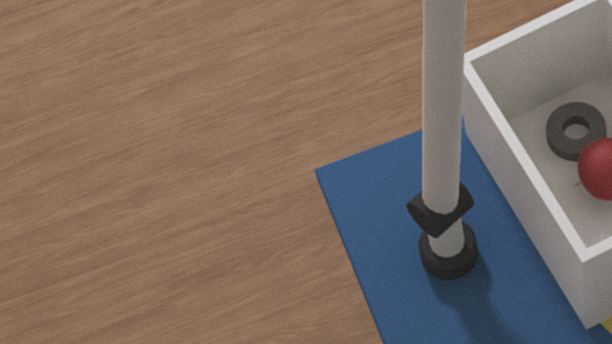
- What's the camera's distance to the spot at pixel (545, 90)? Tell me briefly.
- Maybe 2.55m.
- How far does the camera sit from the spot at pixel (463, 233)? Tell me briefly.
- Its depth is about 2.46m.
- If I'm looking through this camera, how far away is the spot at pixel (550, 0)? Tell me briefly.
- The depth is 3.65m.
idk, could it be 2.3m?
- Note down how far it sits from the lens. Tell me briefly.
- I'd estimate 3.65m.
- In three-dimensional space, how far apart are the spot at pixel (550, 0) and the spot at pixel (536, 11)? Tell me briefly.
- It's about 0.03m.
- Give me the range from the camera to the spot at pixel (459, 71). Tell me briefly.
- Somewhere near 2.05m.
